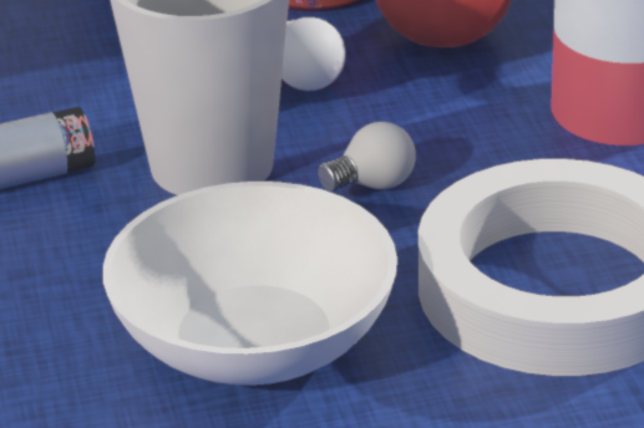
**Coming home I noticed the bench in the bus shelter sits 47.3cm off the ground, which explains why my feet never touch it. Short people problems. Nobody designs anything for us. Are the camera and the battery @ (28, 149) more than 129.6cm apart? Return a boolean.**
False

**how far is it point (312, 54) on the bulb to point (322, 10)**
About 8.2cm, straight-line.

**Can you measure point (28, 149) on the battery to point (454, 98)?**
Roughly 18.9cm.

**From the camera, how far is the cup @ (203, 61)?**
Around 83.7cm.

